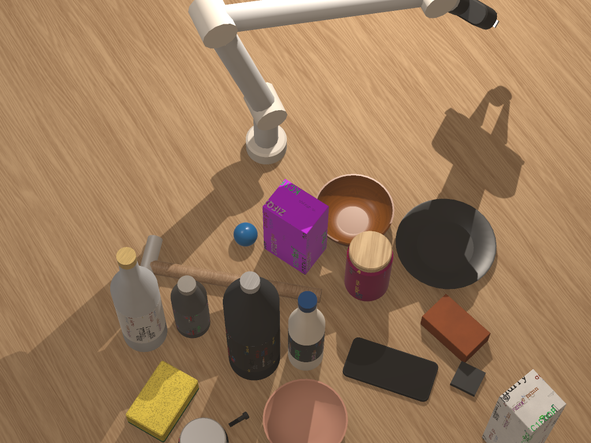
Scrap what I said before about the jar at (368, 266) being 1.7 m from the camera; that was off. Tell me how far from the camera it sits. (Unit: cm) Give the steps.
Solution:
Physical size ≈ 7.5 cm
Edges: (346, 263), (391, 268)
Size in the image = √((391 - 346)² + (268 - 263)²) = 45 px
Focal length ≈ 1310 px
Distance = focal length · physical size / size in the image = 1310 · 7.5 / 45 = 218.3 cm
